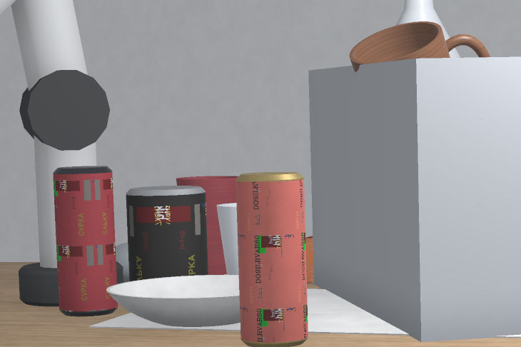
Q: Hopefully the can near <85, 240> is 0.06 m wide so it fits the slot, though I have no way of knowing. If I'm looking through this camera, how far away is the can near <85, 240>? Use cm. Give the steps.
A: Real size ≈ 5.1 cm
Edges: (56, 242), (114, 239)
Size in pixels = √((114 − 56)² + (242 − 239)²) = 58 px
Focal length ≈ 1510 px
Depth = focal length × real size / size in pixels = 1510 × 5.1 / 58 = 132.8 cm
